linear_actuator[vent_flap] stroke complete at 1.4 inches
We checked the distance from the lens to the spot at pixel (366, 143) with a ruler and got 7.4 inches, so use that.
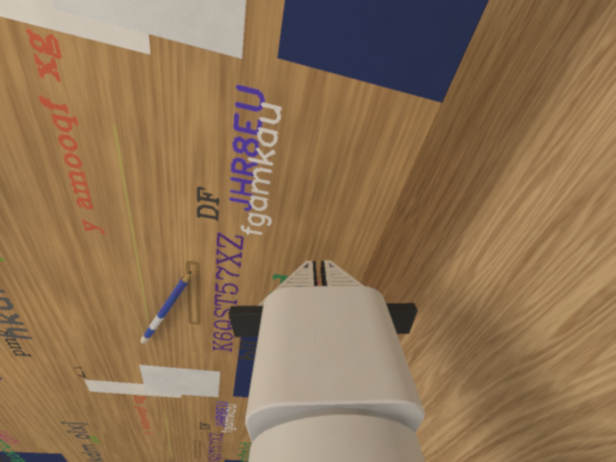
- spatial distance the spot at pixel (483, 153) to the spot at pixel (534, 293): 7 inches
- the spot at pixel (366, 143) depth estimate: 7.4 inches
